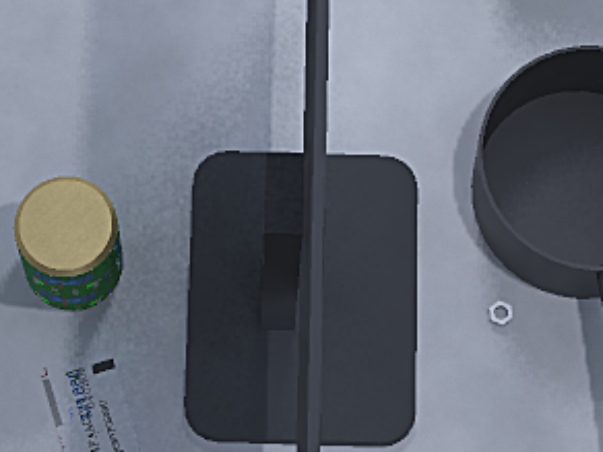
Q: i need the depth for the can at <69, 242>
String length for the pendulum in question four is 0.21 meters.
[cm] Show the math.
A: Actual size ~ 7.2 cm
Opposite edges: (19, 252), (119, 235)
Size in pixels = sqrt((119 - 19)**2 + (252 - 235)**2) = 101 px
Focal length ~ 2770 px
Depth = focal length * actual size / size in pixels = 2770 * 7.2 / 101 = 197.5 cm
